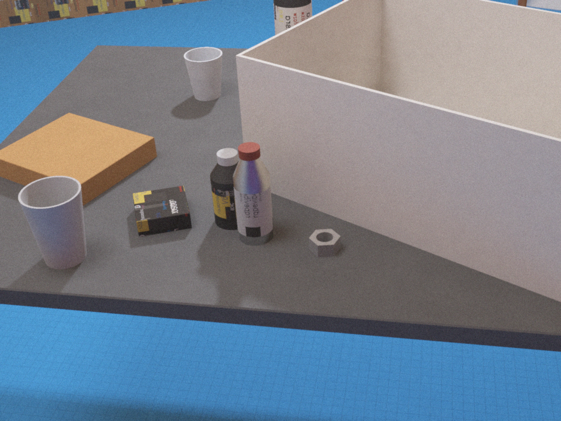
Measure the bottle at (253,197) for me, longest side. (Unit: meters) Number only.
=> 0.152
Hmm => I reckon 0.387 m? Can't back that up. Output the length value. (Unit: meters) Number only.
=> 0.152
